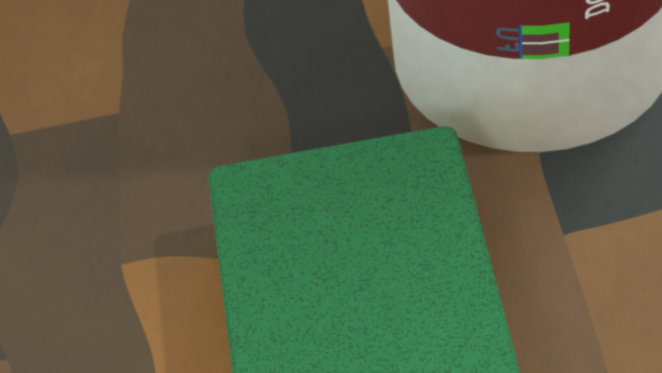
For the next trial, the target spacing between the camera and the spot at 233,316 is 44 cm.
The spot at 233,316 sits 41 cm from the camera.
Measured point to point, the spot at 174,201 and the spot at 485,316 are 12 cm apart.
